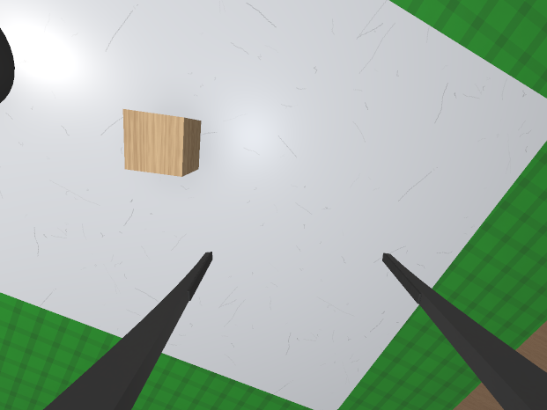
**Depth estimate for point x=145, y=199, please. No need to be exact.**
25 centimetres

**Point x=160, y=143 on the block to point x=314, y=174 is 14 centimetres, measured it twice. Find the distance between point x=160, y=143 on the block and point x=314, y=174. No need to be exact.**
14 centimetres

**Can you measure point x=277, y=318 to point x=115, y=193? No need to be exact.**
22 centimetres

